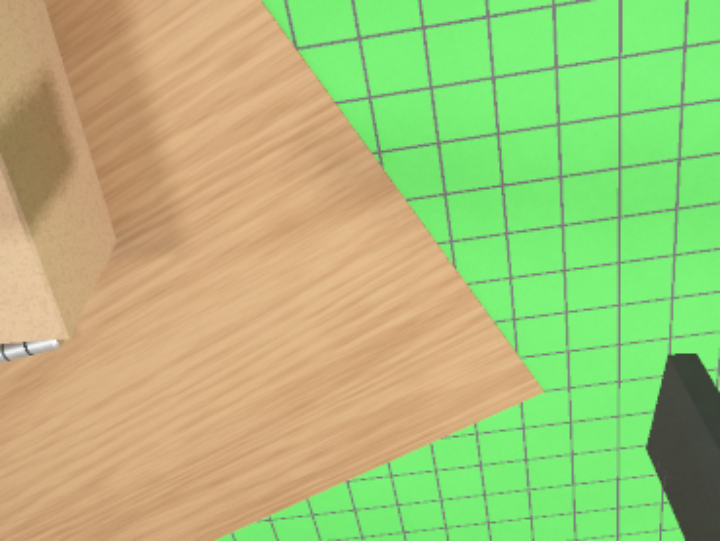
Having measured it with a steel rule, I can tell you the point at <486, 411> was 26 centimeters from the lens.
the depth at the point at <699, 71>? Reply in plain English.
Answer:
The camera is separated from the point at <699, 71> by 19.2 centimeters.
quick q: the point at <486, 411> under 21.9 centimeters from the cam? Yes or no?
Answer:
no
